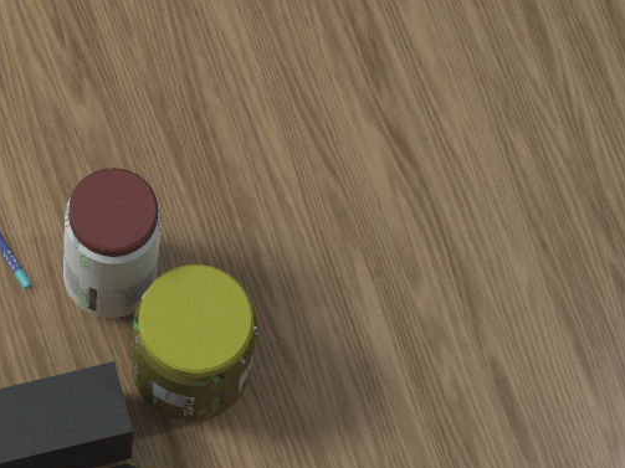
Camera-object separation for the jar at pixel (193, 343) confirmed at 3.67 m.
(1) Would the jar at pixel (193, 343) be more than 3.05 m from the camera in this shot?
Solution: yes
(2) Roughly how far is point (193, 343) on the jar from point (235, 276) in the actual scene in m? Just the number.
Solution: 0.19
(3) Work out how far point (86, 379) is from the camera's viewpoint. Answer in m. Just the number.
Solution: 3.71
